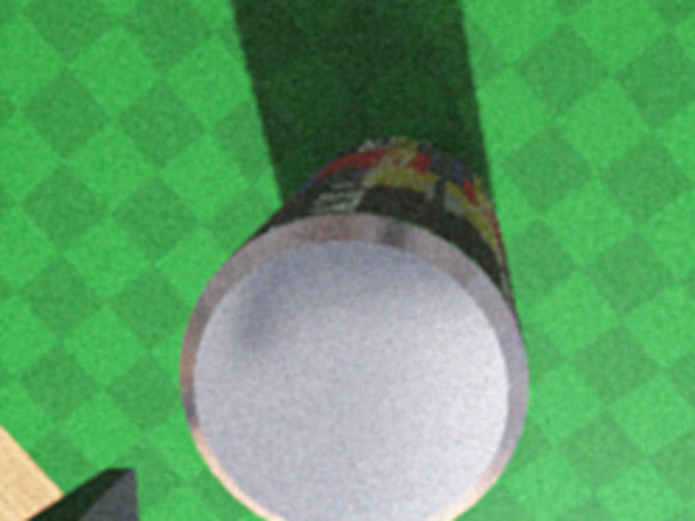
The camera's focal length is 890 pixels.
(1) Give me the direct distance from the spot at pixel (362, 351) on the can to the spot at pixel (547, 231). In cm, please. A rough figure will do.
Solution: 13 centimetres
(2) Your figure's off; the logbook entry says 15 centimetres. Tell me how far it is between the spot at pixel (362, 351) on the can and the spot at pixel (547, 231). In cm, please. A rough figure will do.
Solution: 15 centimetres
